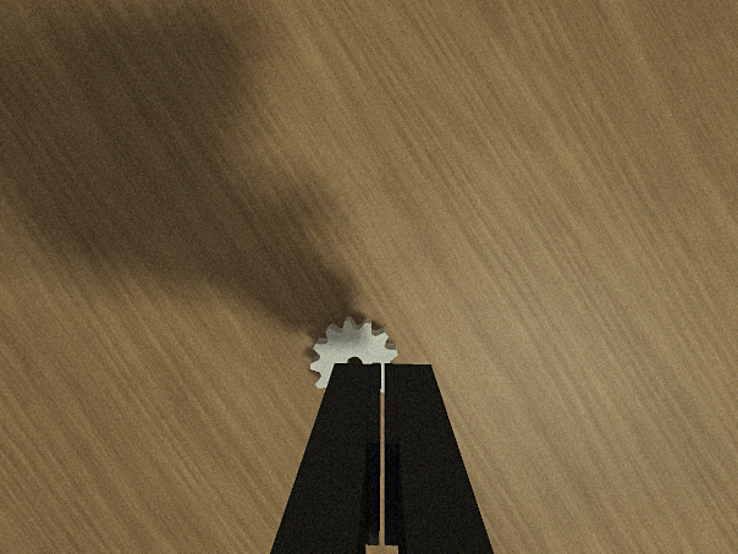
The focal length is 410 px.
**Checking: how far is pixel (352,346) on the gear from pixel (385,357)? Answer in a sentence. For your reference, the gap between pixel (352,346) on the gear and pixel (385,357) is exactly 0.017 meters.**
Going straight from pixel (352,346) on the gear to pixel (385,357) covers 0.017 meters.

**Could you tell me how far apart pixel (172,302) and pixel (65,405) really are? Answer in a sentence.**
In the real scene, pixel (172,302) and pixel (65,405) are separated by 0.082 meters, point to point.

